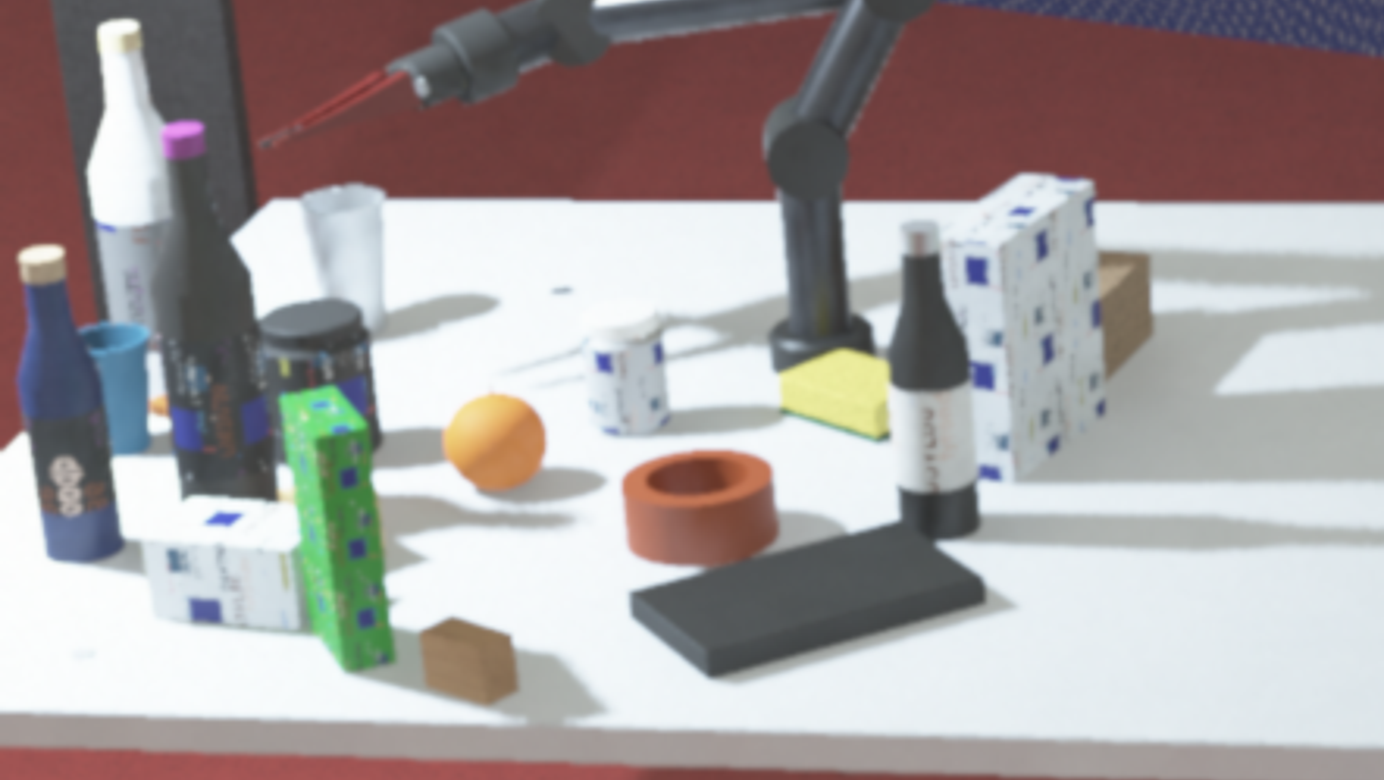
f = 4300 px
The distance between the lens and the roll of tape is 3.1 metres.
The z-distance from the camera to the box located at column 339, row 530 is 2.9 metres.
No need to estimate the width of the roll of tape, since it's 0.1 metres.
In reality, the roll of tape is 0.1 metres wide.
